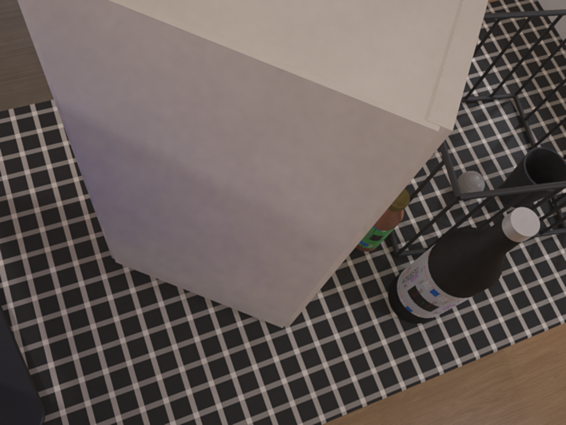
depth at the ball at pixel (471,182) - 88.2 centimeters
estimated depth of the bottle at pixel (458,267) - 64.5 centimeters
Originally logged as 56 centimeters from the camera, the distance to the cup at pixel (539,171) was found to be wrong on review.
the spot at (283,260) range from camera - 56.2 centimeters
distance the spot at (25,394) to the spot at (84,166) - 34.2 centimeters
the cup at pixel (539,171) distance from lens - 90.2 centimeters
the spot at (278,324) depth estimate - 78.2 centimeters
